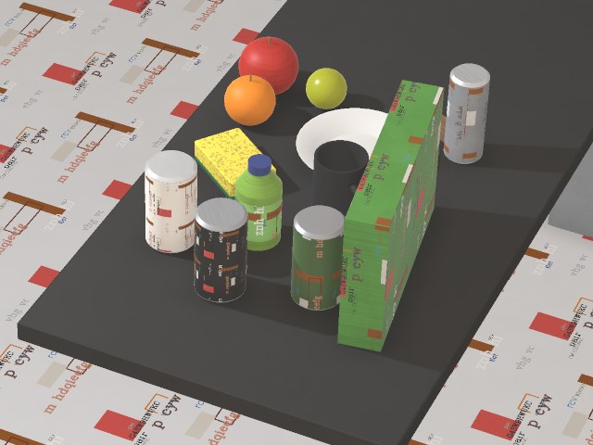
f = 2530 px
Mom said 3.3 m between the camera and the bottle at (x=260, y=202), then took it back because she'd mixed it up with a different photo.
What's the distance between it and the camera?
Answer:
3.21 m
